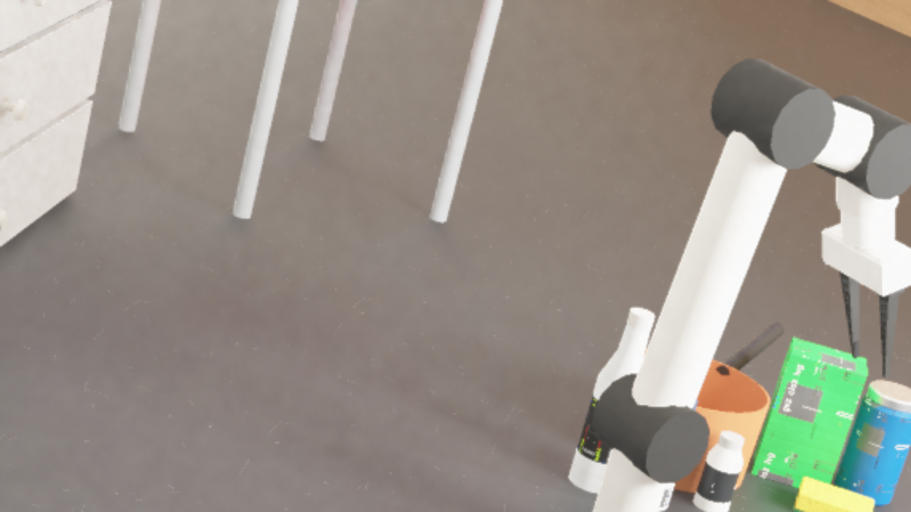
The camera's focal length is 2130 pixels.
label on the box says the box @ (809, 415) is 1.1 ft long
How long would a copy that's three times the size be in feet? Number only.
3.3
